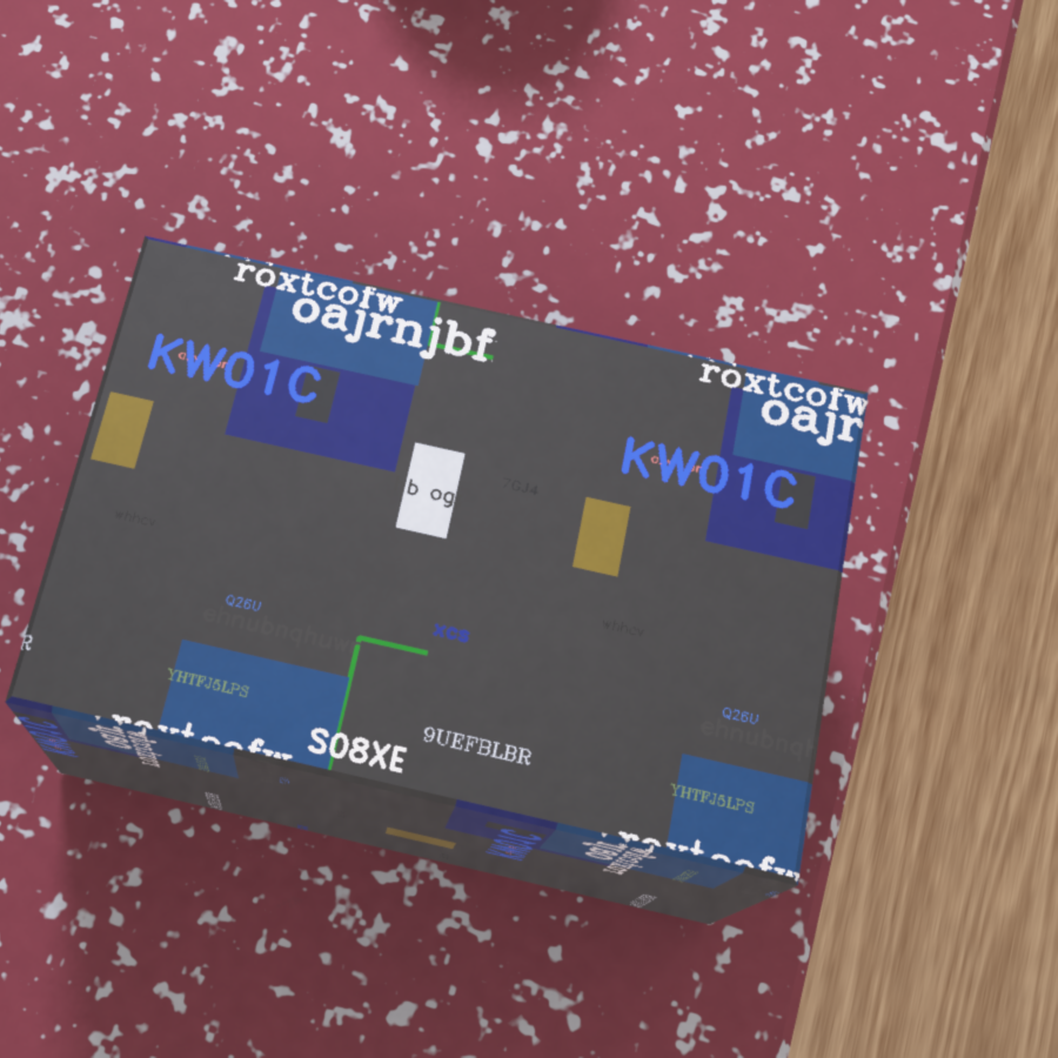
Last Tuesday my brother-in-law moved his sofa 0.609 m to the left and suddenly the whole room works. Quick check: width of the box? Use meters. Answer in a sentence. The width of the box is 0.103 m.
